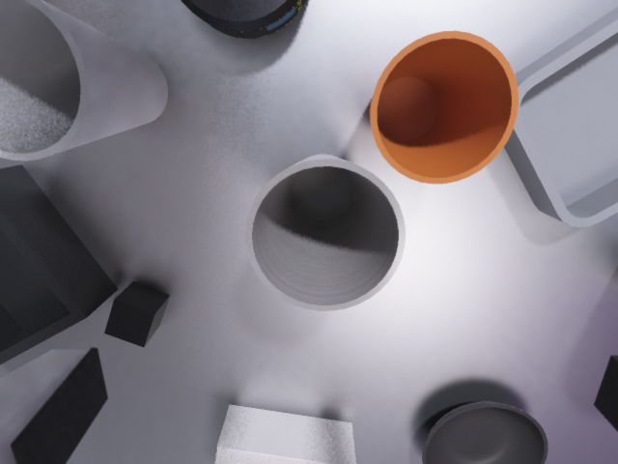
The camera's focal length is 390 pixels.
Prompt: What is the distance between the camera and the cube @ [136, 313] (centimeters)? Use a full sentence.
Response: The depth of the cube @ [136, 313] is 27.6 centimetres.

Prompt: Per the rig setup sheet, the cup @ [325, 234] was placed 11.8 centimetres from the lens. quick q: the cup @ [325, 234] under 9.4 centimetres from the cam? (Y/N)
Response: N.

